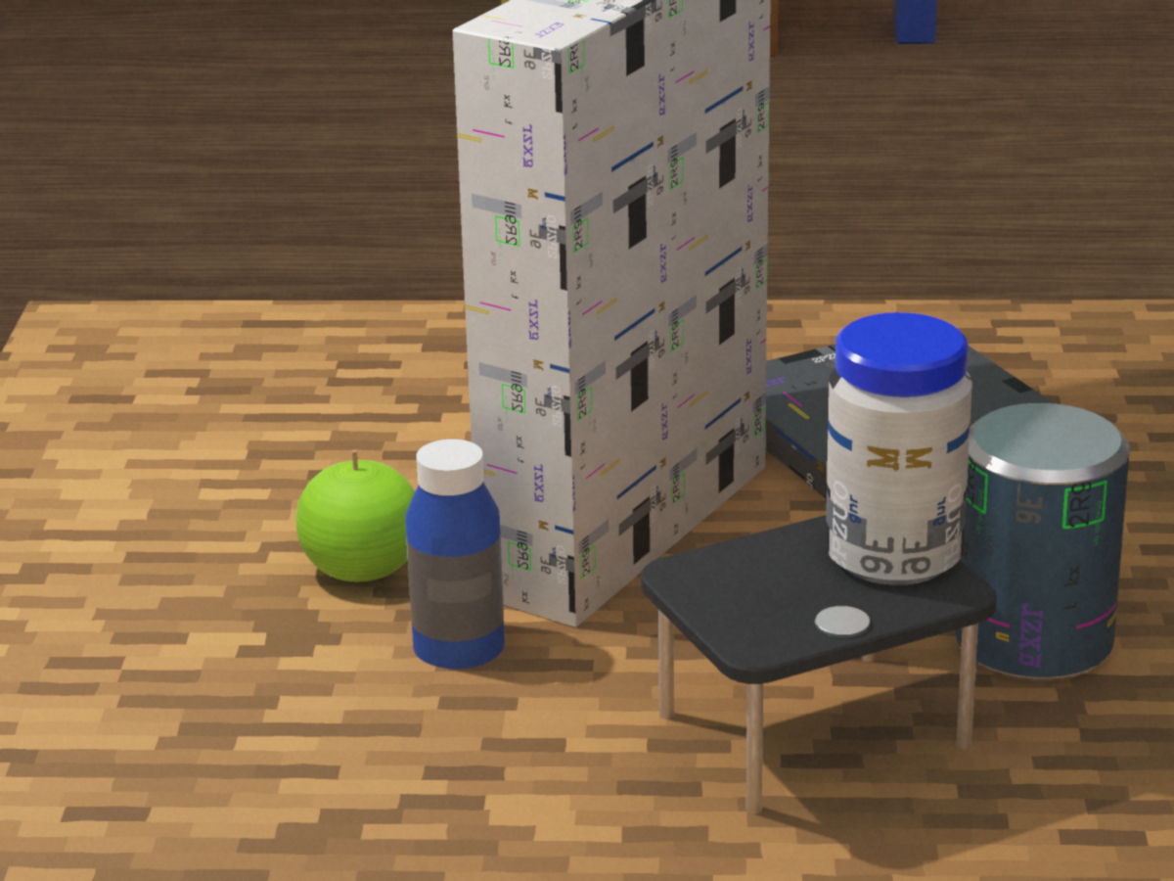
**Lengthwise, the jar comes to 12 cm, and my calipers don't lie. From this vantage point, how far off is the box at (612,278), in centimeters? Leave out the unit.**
128.6

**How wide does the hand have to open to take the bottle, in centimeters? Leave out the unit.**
4.4

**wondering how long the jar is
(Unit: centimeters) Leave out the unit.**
12

